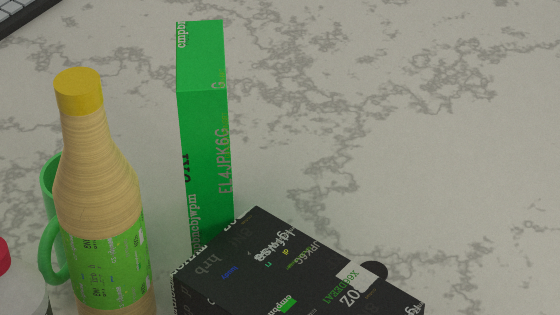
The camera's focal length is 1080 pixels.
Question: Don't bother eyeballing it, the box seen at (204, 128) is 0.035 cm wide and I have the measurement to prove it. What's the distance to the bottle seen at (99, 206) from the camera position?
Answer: 0.727 m

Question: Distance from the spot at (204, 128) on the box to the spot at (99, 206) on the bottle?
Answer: 0.099 m

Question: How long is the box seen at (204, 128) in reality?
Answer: 0.173 m

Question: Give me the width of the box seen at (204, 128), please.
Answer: I think there's been a mix-up: it looks like 0.035 m, not 0.035 cm.

